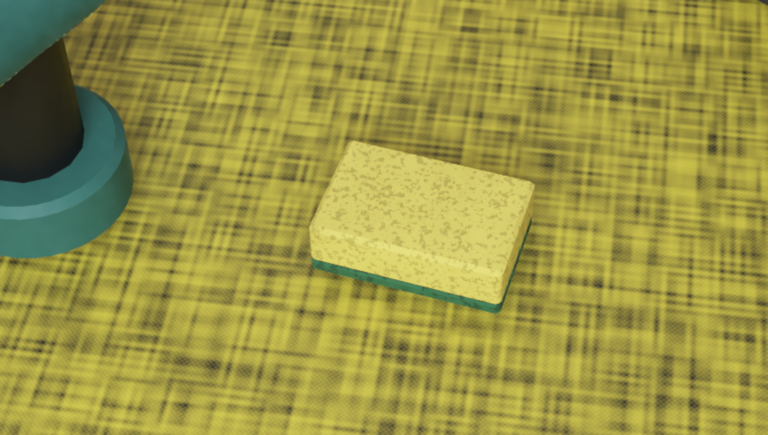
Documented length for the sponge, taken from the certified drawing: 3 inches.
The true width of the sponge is 2 inches.
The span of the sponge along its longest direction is 3 inches.
